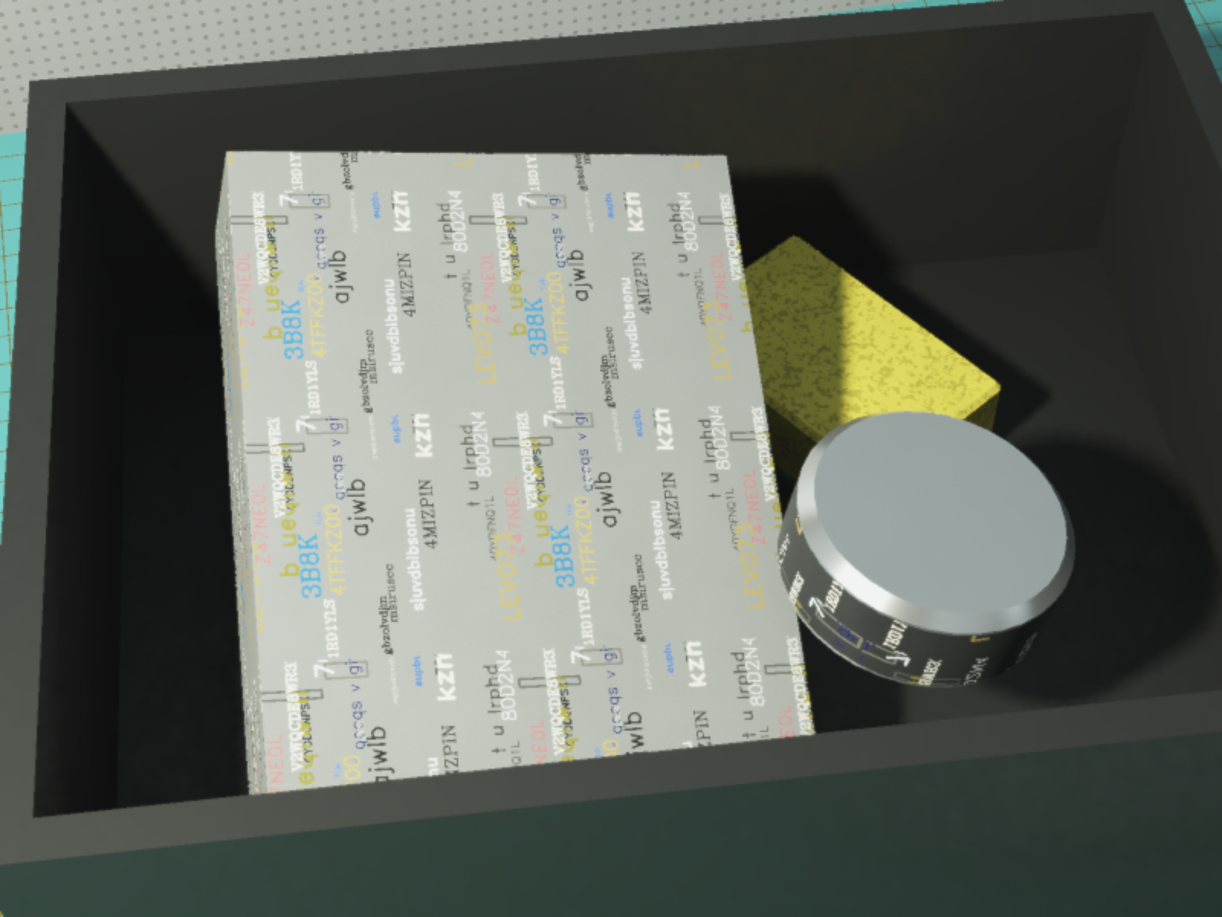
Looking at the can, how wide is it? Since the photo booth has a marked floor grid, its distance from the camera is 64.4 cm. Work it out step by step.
Depth = 64.4 cm (given)
Edges: (796, 485), (1051, 612)
Span in pixels = sqrt((1051 - 796)^2 + (612 - 485)^2) = 285 px
Focal length: about 2200 px
True span = depth * span in pixels / focal length = 64.4 * 285 / 2200 = 8.3 cm
